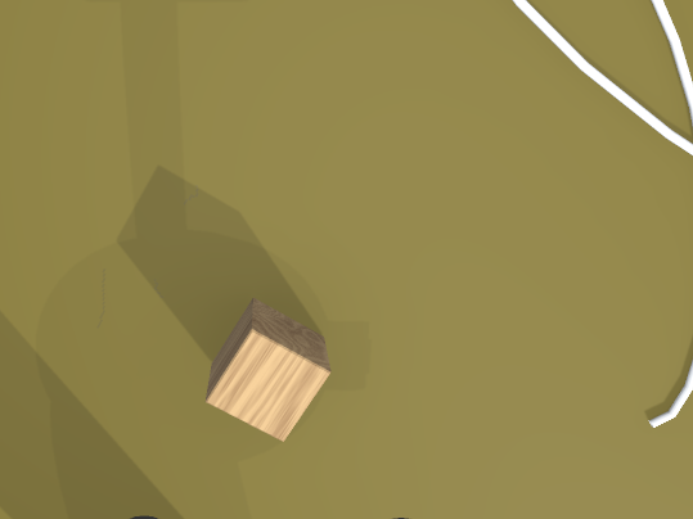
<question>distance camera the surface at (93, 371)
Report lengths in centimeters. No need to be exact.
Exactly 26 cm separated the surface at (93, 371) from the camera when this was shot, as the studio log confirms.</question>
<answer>The camera is 26 cm from the surface at (93, 371).</answer>
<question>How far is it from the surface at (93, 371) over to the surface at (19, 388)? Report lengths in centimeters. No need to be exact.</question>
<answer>I get 3 cm.</answer>
